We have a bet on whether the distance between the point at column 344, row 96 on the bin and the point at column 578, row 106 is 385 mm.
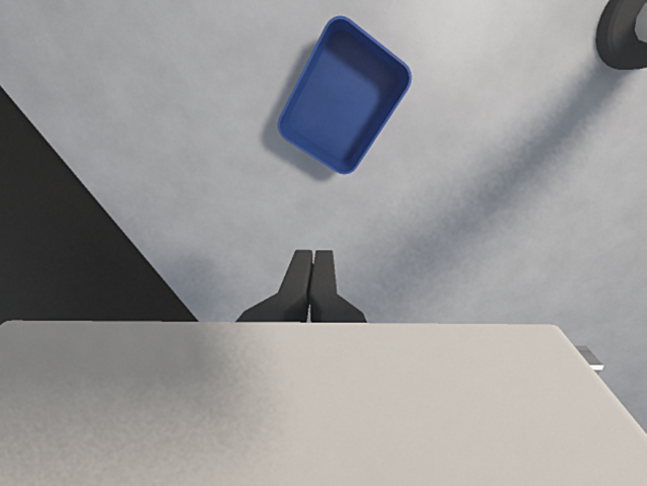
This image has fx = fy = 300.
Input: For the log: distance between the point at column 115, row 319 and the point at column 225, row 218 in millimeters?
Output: about 315 mm
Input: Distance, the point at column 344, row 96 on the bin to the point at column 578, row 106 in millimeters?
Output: about 279 mm
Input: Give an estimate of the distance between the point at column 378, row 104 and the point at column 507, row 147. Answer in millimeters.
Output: about 173 mm
